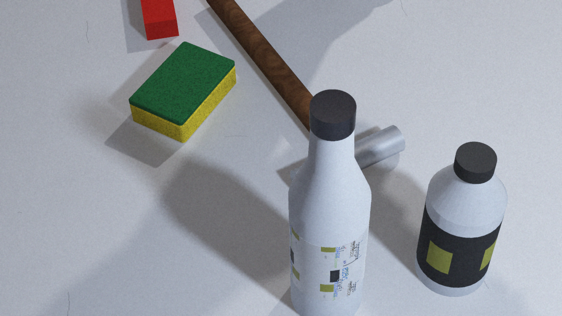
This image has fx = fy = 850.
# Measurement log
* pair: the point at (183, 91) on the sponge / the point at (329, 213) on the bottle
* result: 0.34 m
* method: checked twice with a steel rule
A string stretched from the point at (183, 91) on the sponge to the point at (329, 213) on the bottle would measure 0.34 m.
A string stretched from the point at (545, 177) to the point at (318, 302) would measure 0.31 m.
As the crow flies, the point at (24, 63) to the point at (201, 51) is 0.23 m.
